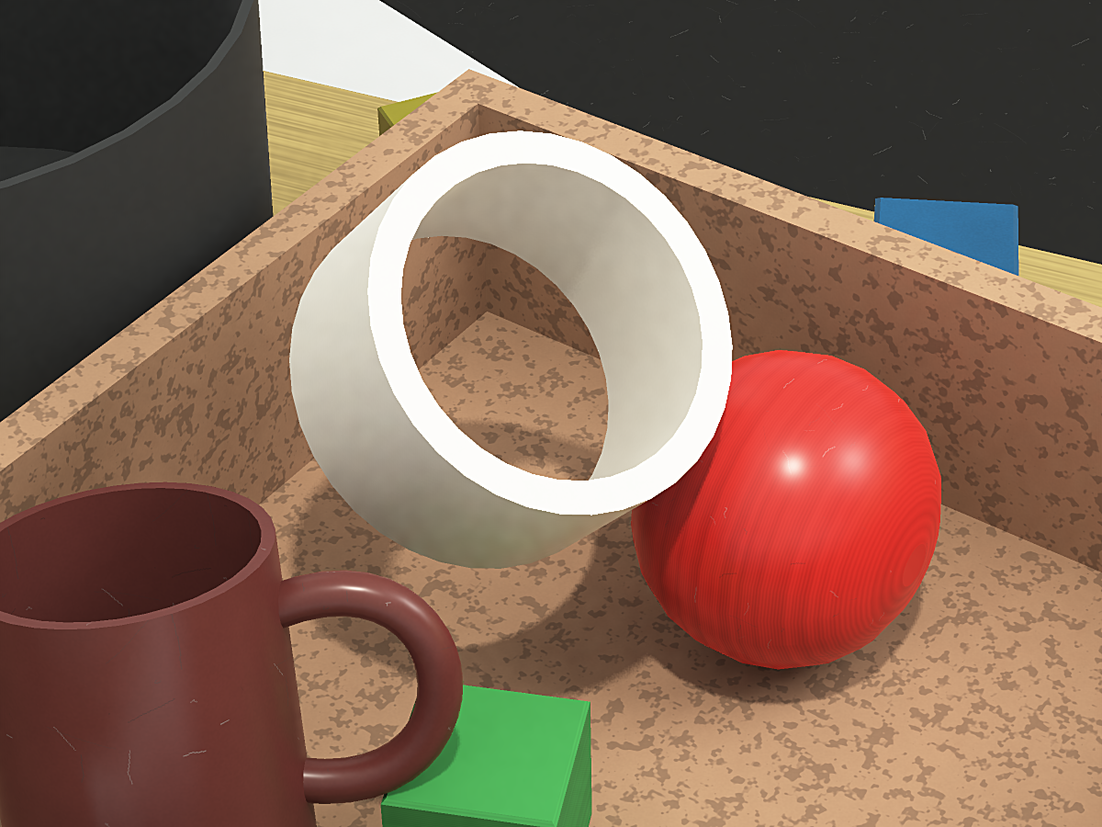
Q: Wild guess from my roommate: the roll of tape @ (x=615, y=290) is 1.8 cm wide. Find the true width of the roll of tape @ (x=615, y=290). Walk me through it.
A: Depth ≈ 66.0 cm
Edge pixels: (345, 501), (678, 211)
Span in the image = √((678 - 345)² + (501 - 211)²) = 442 px
Focal length ≈ 2830 px
True span = depth · span in the image / focal length = 66.0 · 442 / 2830 = 10.3 cm
